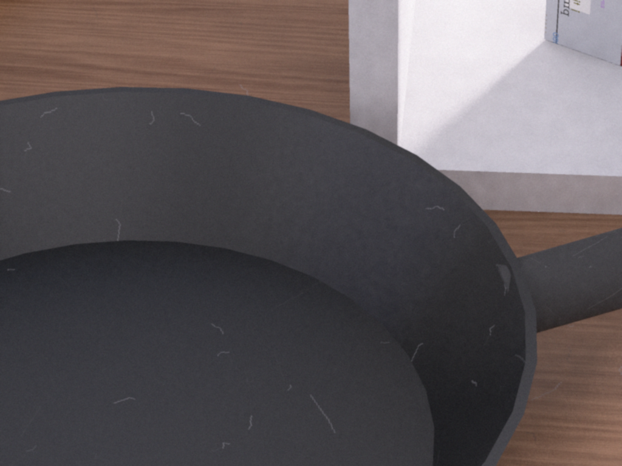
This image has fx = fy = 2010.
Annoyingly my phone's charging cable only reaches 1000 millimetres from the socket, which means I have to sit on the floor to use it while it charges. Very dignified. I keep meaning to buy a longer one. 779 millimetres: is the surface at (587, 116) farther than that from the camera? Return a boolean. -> False
